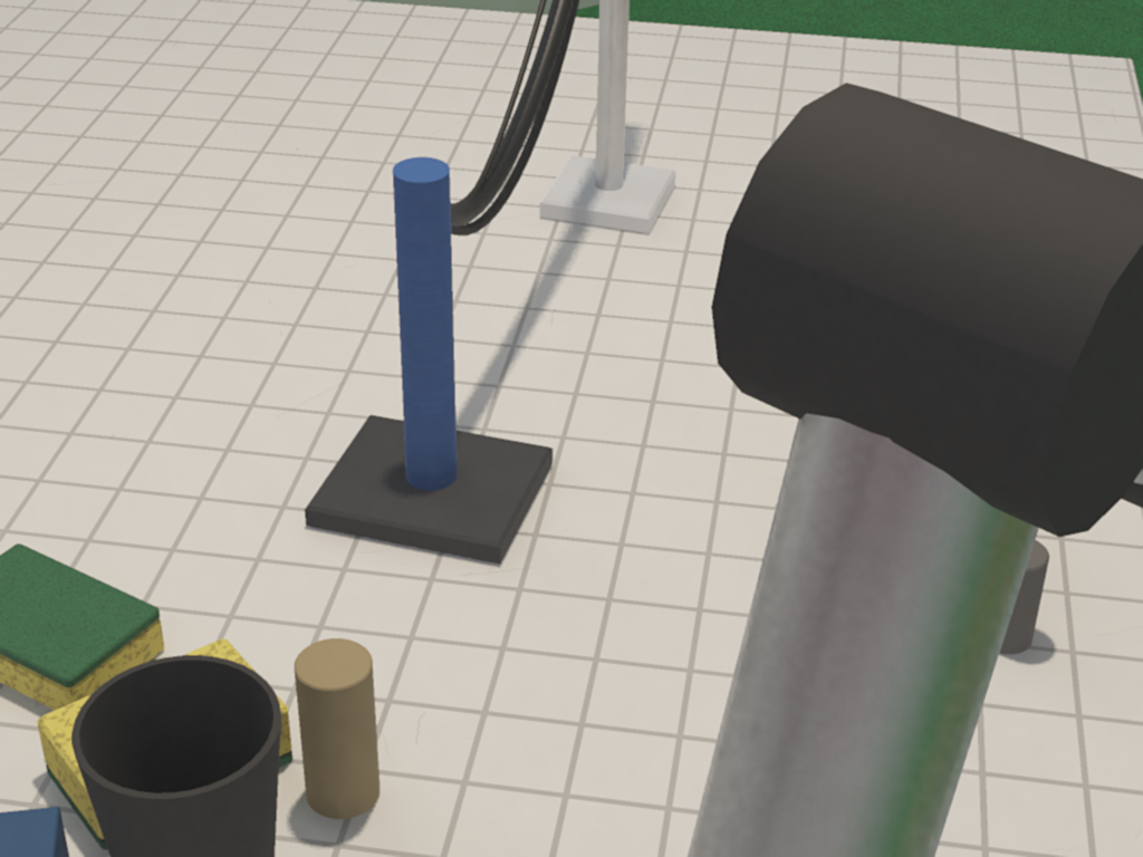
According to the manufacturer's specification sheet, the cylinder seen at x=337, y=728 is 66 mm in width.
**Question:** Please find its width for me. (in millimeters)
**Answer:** 66 mm.

